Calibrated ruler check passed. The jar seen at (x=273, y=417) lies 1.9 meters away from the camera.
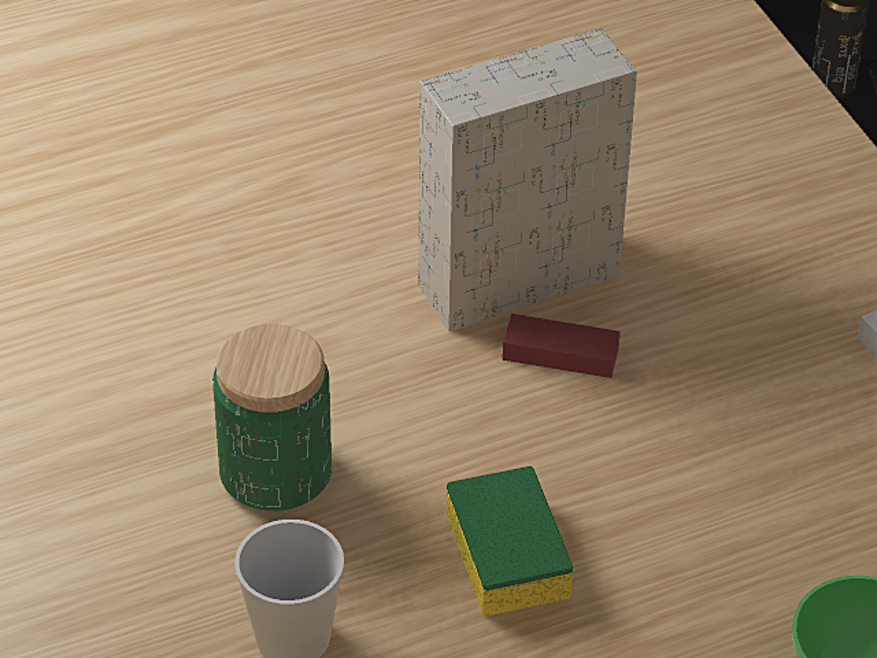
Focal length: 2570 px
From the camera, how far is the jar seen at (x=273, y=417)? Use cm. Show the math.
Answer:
Depth ≈ 190.0 cm (as stated)
There's nothing to calculate: the depth is 190.0 cm.
